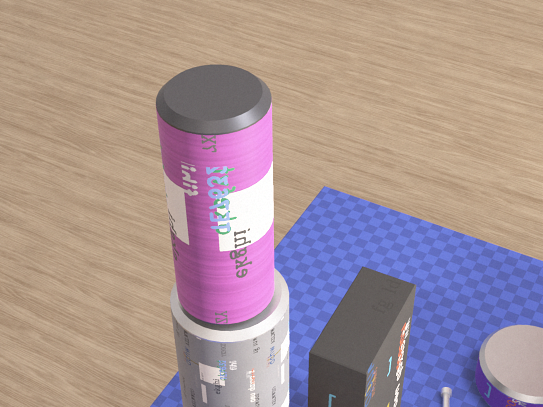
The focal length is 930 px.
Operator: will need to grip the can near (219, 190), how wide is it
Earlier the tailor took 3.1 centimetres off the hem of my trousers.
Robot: approximately 5.2 centimetres
